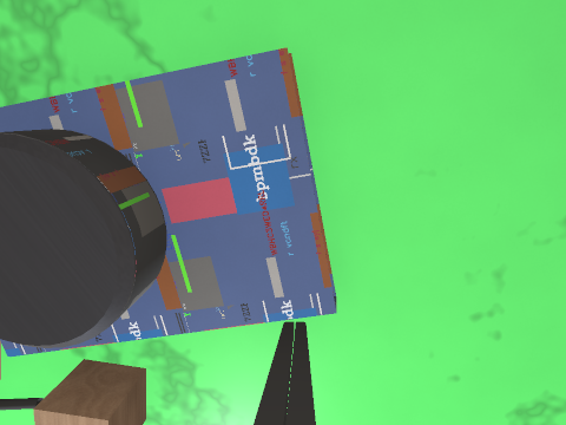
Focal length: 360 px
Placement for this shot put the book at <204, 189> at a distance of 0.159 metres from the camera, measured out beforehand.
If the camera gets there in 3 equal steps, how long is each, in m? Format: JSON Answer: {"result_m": 0.053}
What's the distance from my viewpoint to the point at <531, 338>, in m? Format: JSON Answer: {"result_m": 0.172}
